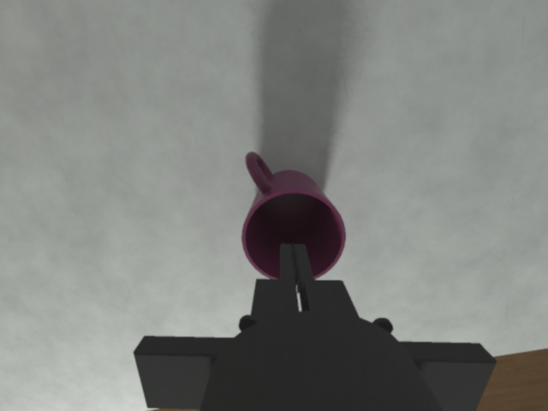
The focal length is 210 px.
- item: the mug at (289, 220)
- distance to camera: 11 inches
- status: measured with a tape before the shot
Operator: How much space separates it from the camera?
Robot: 11 inches
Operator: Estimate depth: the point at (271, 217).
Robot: 11 inches
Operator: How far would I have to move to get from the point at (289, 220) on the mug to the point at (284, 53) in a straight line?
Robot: 7 inches
